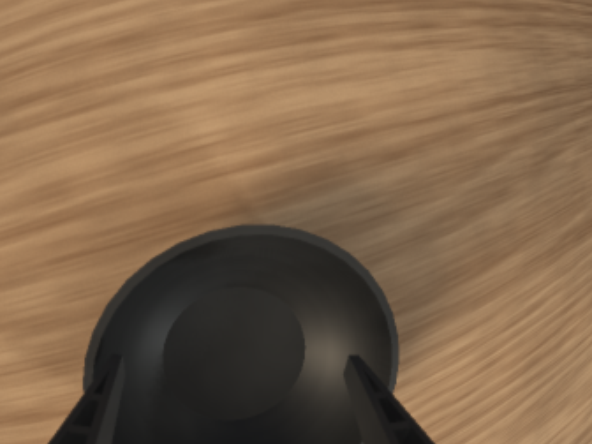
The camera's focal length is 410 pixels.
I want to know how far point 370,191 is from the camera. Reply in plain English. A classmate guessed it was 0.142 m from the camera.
Along the camera's viewing axis, point 370,191 is 0.173 m out.
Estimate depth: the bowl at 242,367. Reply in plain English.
The depth at the bowl at 242,367 is 0.155 m.
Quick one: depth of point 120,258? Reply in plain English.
The camera sees point 120,258 at a depth of 0.141 m.
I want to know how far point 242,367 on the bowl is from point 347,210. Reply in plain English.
Measured in 3D, the distance from point 242,367 on the bowl to point 347,210 is 0.077 m.
